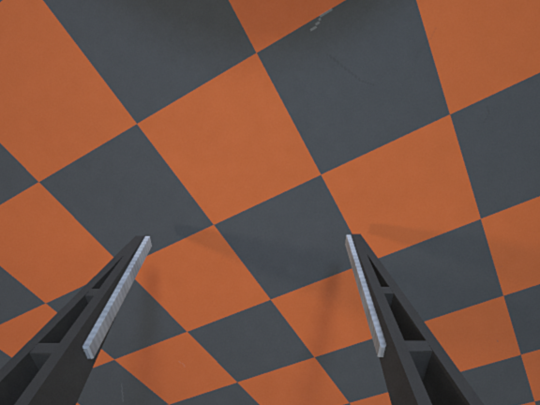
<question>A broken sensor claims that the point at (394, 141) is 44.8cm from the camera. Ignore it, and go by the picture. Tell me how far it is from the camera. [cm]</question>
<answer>10.7cm</answer>
